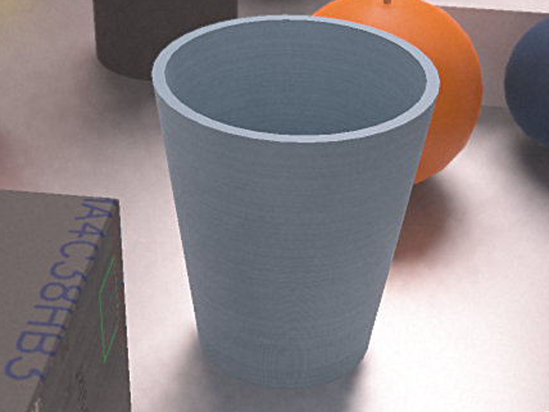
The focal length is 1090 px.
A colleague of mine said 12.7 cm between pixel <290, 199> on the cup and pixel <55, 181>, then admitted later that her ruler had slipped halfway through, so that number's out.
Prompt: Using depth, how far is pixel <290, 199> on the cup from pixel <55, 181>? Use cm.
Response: 14.9 cm

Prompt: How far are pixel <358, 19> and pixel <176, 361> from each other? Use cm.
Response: 12.3 cm

